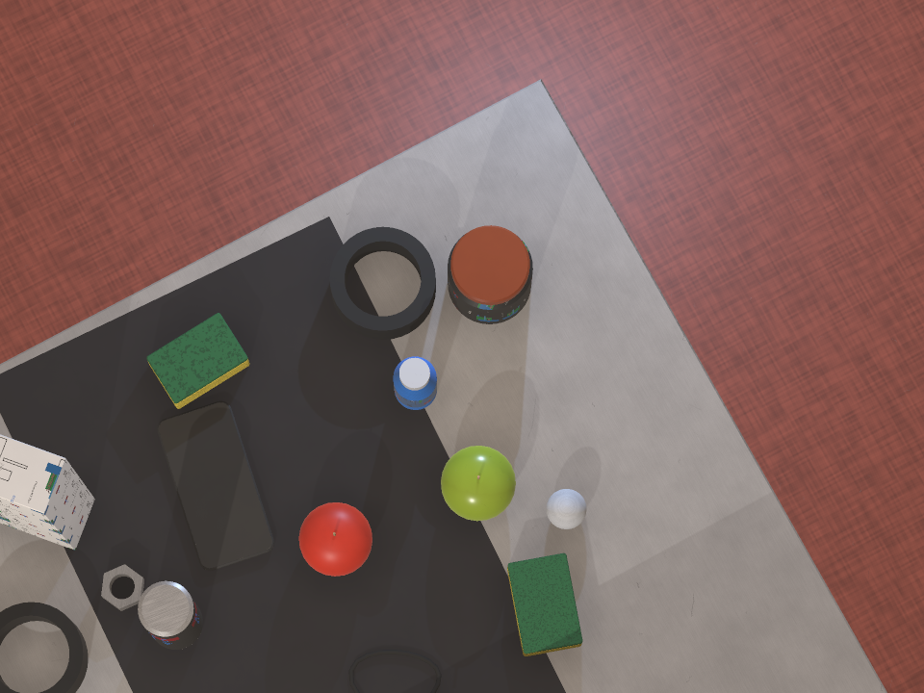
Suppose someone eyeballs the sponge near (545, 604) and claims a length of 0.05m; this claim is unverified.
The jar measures 0.08m across.
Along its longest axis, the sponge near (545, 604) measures 0.09m.
